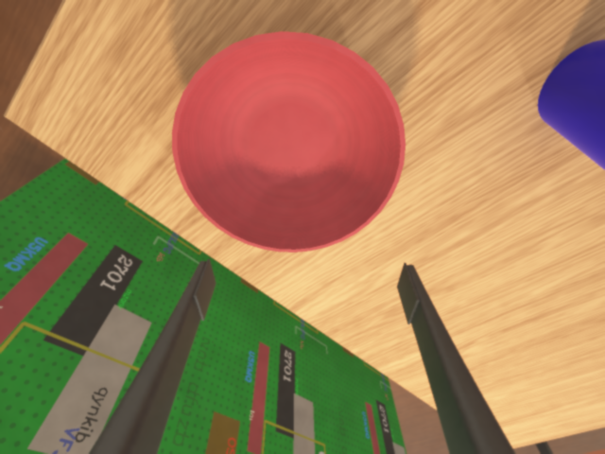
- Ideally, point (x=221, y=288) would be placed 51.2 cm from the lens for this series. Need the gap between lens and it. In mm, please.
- roughly 565 millimeters
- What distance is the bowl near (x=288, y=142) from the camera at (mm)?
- roughly 209 millimeters
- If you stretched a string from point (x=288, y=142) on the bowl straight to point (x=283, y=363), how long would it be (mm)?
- roughly 498 millimeters
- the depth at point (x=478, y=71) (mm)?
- roughly 187 millimeters
